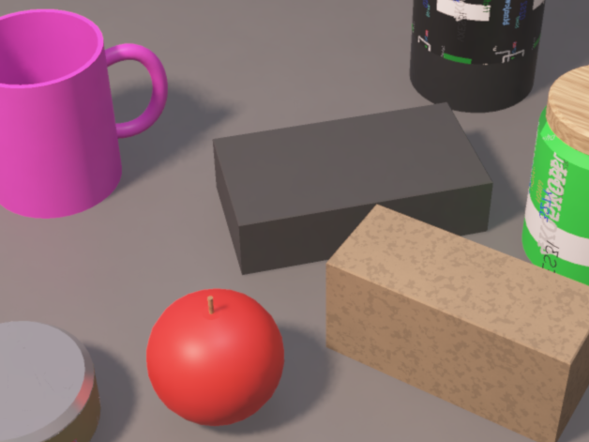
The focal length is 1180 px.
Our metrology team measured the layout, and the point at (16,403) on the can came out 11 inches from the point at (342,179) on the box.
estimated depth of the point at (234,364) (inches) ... 27
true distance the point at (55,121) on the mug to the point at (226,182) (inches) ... 5
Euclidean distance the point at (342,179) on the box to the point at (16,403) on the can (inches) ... 11
